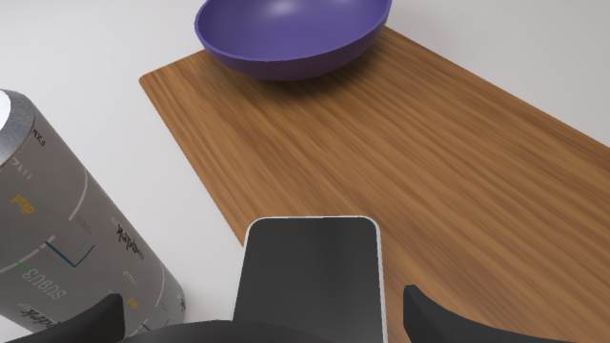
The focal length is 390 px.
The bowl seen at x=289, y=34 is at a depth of 370 mm.
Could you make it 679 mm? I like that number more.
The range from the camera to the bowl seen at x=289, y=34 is 370 mm.
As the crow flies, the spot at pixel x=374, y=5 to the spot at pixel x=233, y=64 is 141 mm.
